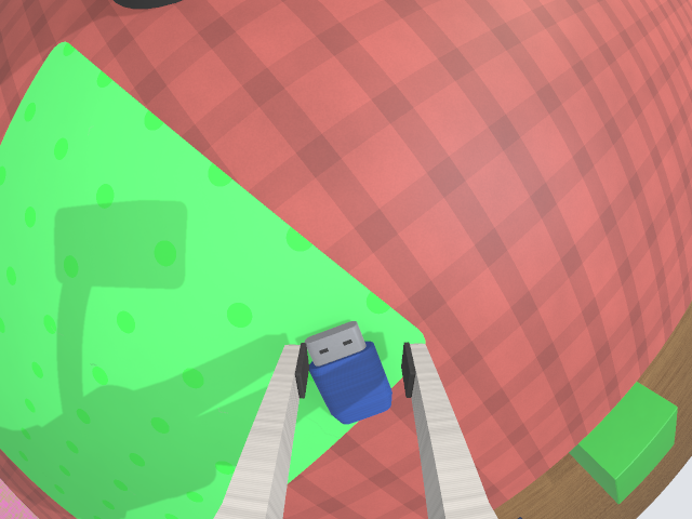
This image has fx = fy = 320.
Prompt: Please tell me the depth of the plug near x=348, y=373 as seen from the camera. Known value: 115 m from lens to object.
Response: It looks closer to 115 millimetres, so I'd double-check that 115 m.

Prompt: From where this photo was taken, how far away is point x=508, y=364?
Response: Looks like 134 millimetres.

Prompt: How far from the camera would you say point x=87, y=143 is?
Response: 101 millimetres from the camera.

